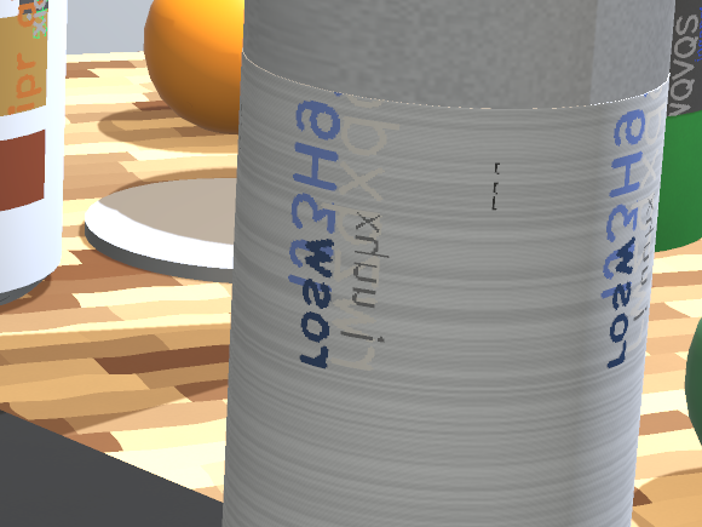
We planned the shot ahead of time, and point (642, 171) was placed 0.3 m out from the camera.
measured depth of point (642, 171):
0.3 m
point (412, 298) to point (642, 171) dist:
0.031 m
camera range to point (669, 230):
0.552 m
